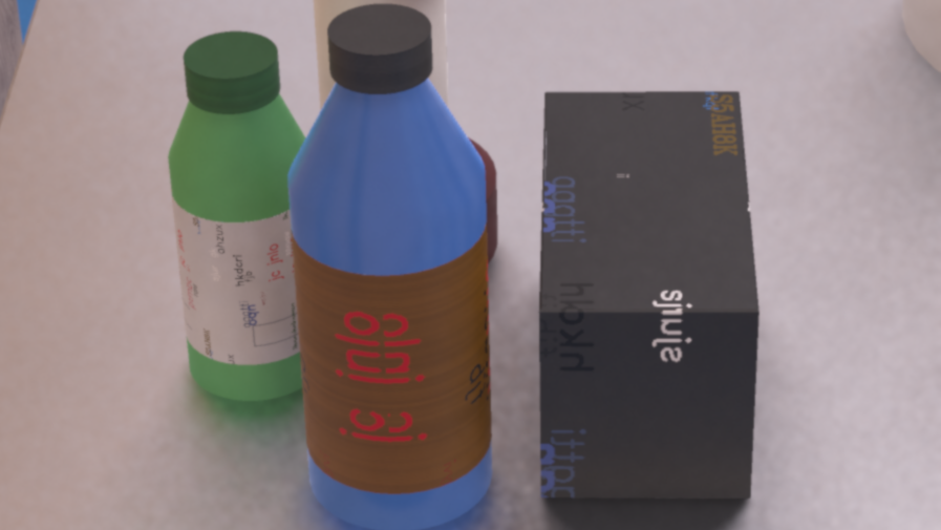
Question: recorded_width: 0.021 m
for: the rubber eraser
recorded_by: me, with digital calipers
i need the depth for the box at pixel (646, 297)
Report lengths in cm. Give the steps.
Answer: Real span ≈ 6.5 cm
Edges: (539, 294), (756, 294)
Apparent span = 756 - 539 = 217 px
Focal length ≈ 2700 px
Depth = focal length * real span / apparent span = 2700 * 6.5 / 217 = 80.9 cm
